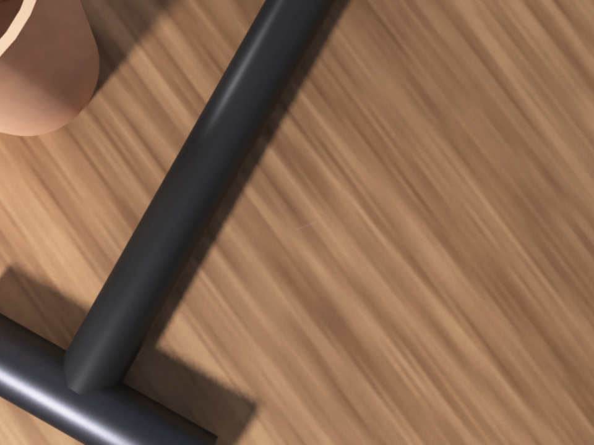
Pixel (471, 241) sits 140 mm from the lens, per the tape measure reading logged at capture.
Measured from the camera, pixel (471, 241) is 140 mm away.
